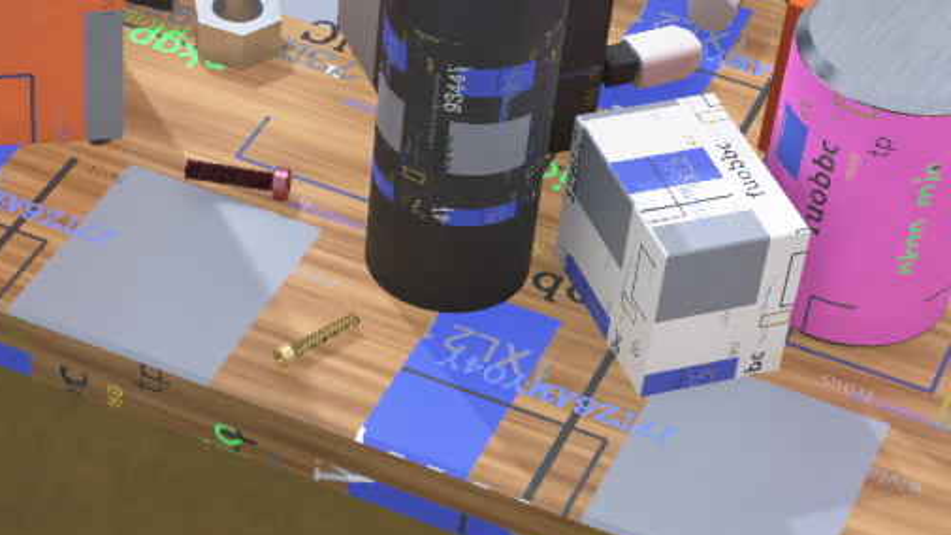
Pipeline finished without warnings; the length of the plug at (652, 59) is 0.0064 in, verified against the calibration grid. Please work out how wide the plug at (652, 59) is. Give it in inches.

It measures about 0.8 in.

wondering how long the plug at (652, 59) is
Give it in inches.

It looks closer to 1.6 in, so I'd double-check that 0.0064 in.

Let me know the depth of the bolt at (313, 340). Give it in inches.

The depth is 36.7 in.

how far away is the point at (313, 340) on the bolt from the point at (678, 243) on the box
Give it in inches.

I'd say 5.2 in.

